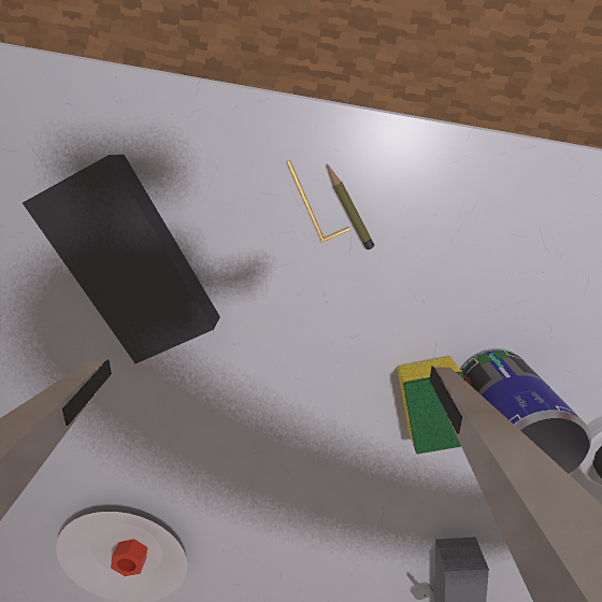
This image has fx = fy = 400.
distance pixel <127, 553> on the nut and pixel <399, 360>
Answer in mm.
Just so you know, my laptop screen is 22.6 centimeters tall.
420
